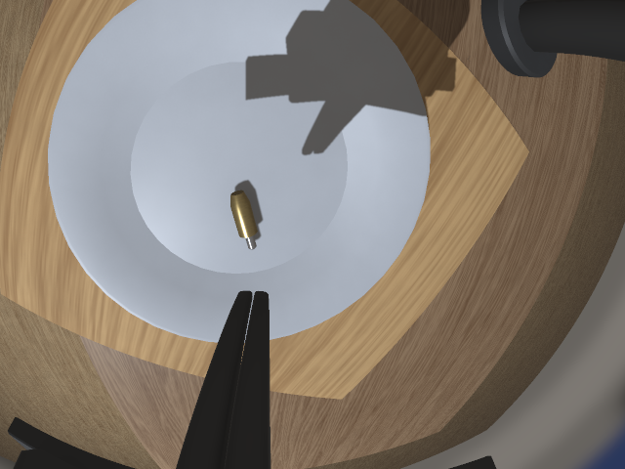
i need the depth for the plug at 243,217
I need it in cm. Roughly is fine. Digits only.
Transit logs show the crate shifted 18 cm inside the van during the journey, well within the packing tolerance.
16
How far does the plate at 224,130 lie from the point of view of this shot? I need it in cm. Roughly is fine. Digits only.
15
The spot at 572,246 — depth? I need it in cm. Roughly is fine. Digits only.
179
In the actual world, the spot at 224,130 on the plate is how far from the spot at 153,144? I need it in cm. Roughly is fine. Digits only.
4
